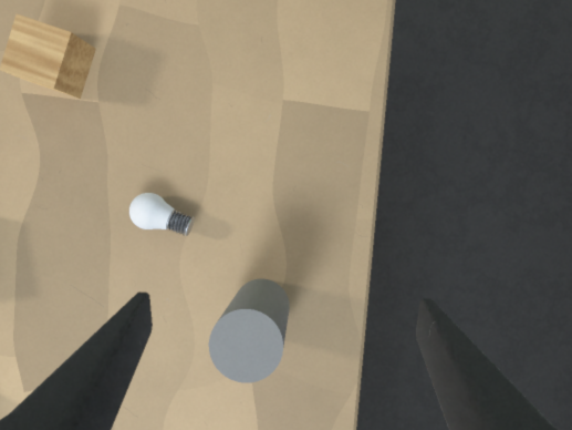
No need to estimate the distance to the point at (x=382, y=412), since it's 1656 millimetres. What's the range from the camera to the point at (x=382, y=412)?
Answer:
1656 millimetres.
